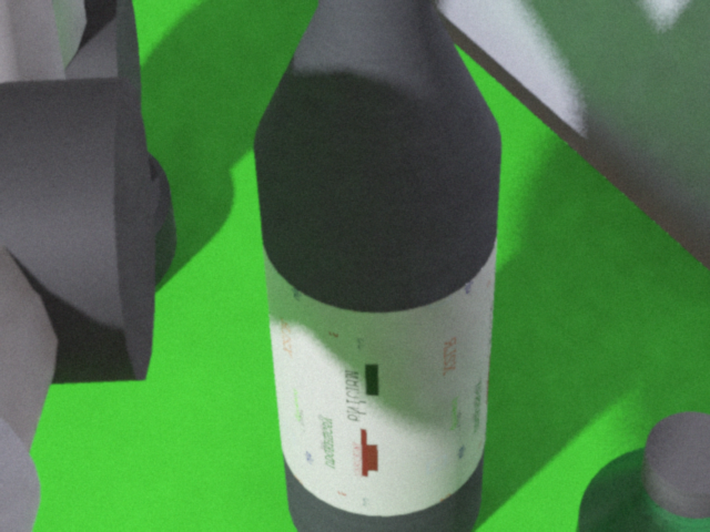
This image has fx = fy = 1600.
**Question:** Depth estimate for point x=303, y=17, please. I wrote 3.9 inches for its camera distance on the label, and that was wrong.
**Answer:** 32.6 inches.

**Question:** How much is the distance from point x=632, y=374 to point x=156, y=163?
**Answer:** 8.9 inches.

